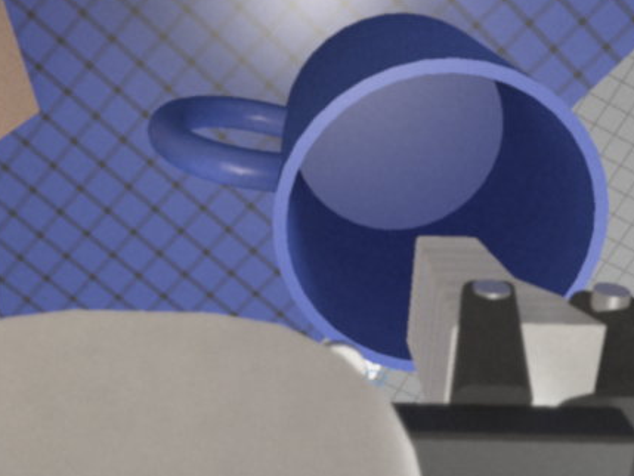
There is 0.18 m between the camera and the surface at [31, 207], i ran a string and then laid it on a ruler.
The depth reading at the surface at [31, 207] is 0.18 m.
